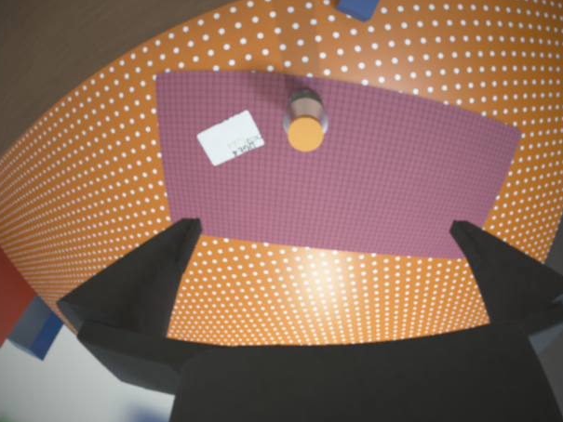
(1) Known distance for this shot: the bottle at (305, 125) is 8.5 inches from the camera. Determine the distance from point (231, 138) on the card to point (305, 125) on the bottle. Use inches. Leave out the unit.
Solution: 7.2
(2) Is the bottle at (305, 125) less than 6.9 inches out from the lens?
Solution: no
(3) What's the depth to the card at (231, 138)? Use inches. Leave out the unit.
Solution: 14.6
